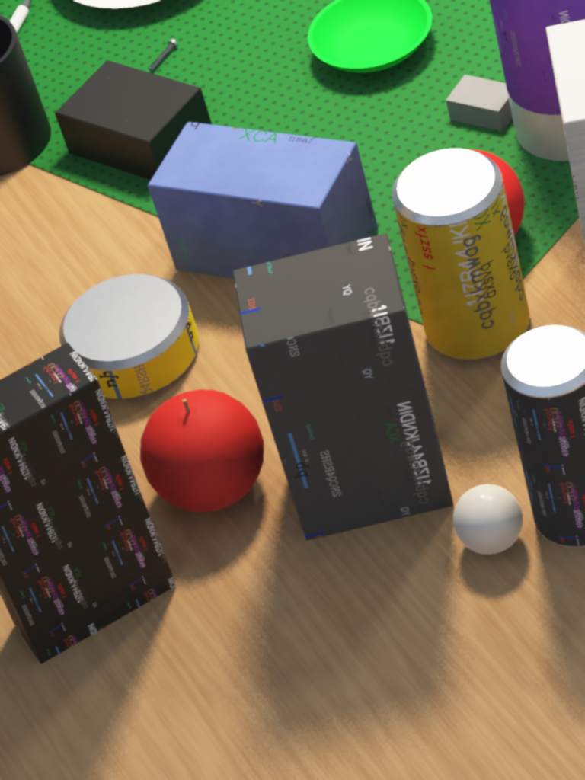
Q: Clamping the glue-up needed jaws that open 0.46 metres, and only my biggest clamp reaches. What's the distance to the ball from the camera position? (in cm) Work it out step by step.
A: Real size ~ 3.9 cm
Edge pixels: (453, 519), (522, 519)
Size in pixels = 522 - 453 = 69 px
Focal length ~ 2550 px
Distance = focal length * real size / size in pixels = 2550 * 3.9 / 69 = 144.1 cm
